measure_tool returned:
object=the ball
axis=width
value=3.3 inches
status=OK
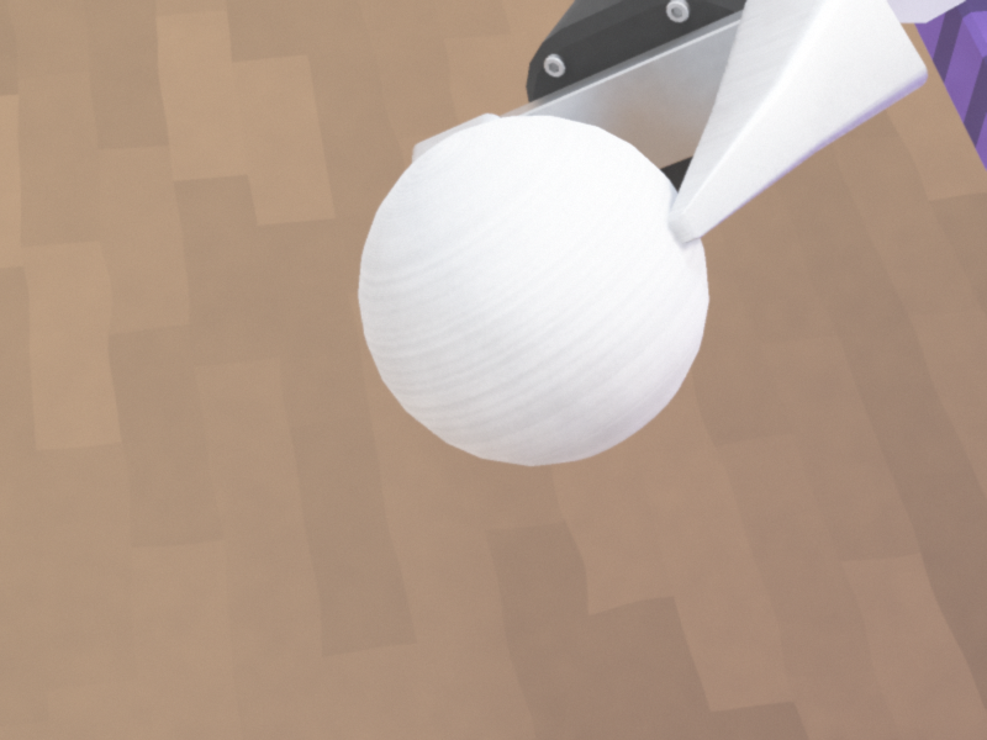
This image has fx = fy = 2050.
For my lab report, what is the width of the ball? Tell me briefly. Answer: 3.3 inches wide.
